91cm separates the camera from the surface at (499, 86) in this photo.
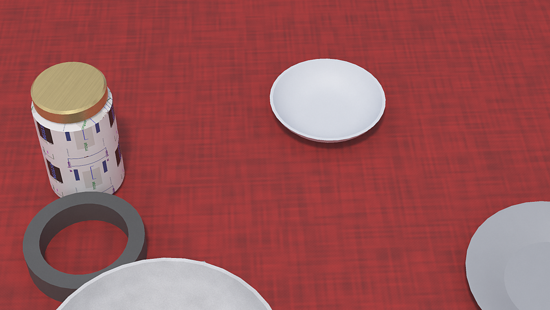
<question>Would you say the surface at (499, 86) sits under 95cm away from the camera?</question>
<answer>yes</answer>
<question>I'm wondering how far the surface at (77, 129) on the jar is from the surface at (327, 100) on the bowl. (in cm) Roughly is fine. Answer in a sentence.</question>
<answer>A string stretched from the surface at (327, 100) on the bowl to the surface at (77, 129) on the jar would measure 26cm.</answer>
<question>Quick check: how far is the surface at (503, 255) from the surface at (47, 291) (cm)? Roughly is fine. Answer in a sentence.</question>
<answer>In the real scene, the surface at (503, 255) and the surface at (47, 291) are separated by 37cm, point to point.</answer>
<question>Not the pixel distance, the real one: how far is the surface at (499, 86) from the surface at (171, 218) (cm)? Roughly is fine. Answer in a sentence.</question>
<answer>The vector from the surface at (499, 86) to the surface at (171, 218) has a length of 34cm.</answer>
